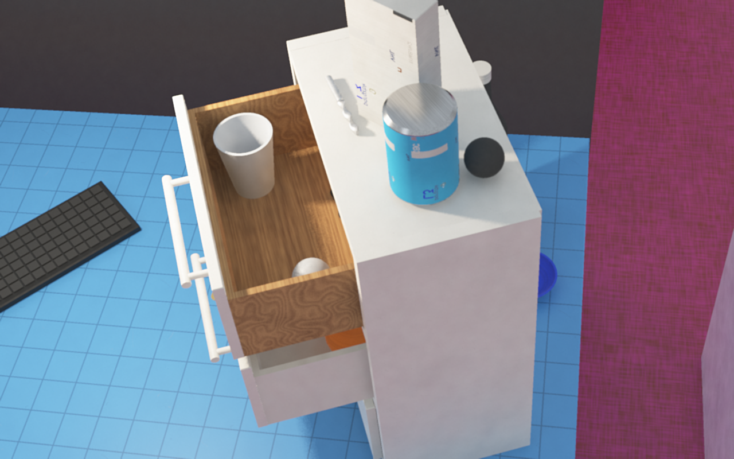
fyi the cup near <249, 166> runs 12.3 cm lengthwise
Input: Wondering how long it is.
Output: 12.3 cm
